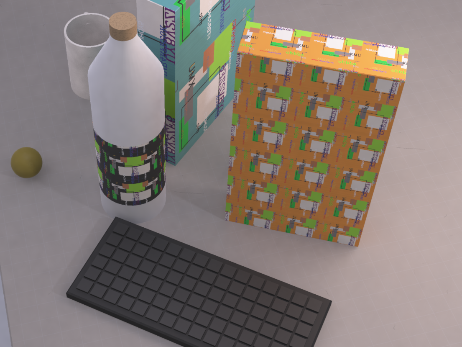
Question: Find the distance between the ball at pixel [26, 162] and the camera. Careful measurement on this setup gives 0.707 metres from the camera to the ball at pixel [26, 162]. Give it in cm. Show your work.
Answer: Depth = 70.7 cm, as given
No estimate is needed, so the answer is 70.7 cm.
